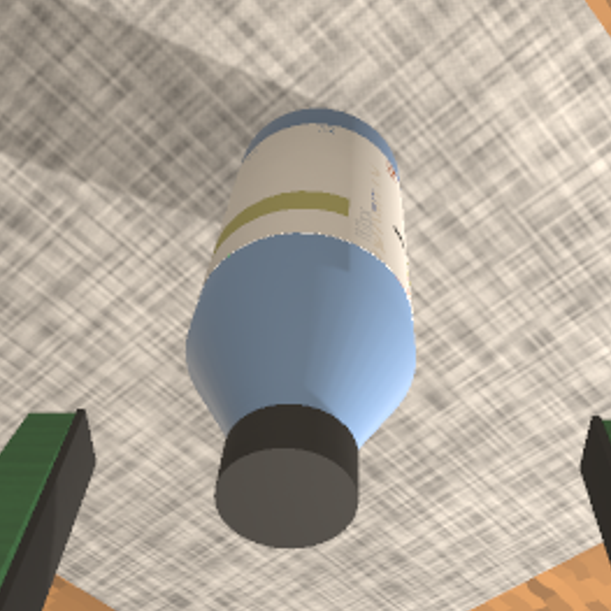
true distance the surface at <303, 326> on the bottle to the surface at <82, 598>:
32.1 cm
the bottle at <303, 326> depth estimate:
18.1 cm
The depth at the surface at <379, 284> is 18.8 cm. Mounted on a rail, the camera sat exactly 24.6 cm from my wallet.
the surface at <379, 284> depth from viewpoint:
18.8 cm
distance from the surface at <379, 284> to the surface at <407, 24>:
10.6 cm
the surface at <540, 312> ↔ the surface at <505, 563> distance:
15.3 cm
